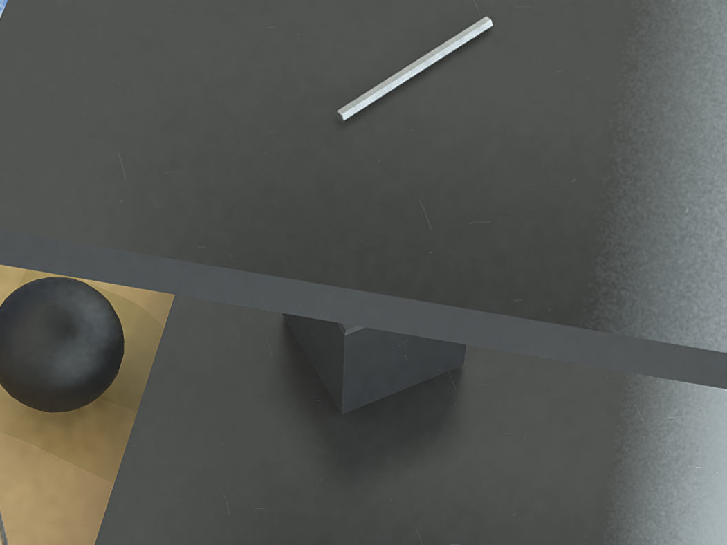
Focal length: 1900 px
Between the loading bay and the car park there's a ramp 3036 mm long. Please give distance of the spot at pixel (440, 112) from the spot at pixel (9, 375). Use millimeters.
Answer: around 330 mm
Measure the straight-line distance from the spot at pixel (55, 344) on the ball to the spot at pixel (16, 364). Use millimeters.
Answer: around 19 mm
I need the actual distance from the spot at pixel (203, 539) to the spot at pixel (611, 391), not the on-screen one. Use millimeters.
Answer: around 184 mm
